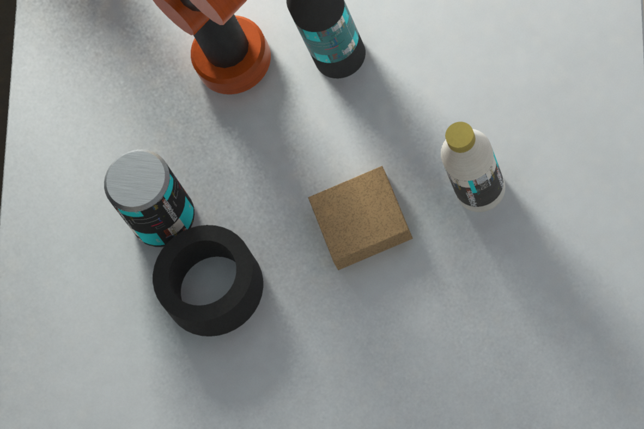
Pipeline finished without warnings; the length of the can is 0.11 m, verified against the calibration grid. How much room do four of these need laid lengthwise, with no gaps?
0.44 m.
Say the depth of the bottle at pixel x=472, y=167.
Around 2.36 m.
